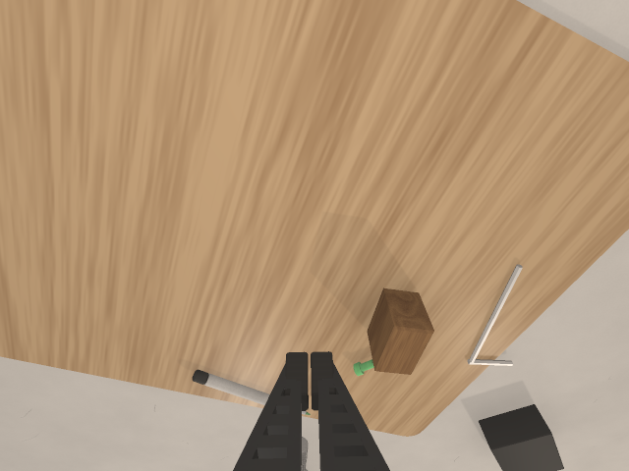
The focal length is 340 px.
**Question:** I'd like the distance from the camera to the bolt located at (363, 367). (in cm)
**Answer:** 21.5 cm

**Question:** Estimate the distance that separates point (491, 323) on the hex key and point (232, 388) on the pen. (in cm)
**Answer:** 16.6 cm

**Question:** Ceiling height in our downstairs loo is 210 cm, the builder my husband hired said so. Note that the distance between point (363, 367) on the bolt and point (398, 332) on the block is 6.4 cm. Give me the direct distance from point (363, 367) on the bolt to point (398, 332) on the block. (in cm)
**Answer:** 6.4 cm

